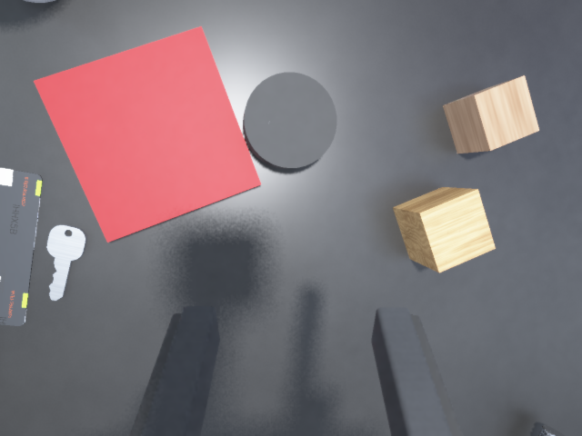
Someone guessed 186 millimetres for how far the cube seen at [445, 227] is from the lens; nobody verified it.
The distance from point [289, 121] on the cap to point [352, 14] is 79 millimetres.
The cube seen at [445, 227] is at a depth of 211 millimetres.
